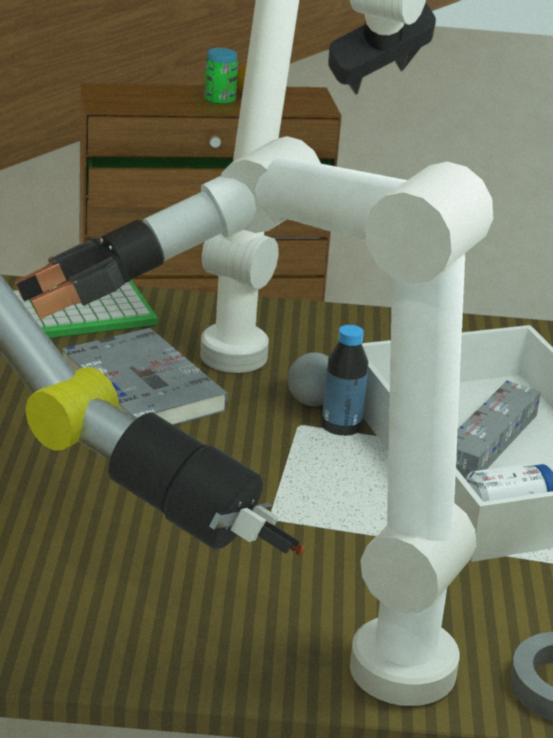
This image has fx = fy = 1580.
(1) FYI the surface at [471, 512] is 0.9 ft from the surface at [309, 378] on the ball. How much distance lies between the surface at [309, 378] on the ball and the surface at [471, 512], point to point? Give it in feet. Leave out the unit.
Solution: 0.9
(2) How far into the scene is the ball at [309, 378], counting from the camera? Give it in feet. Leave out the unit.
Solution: 5.3
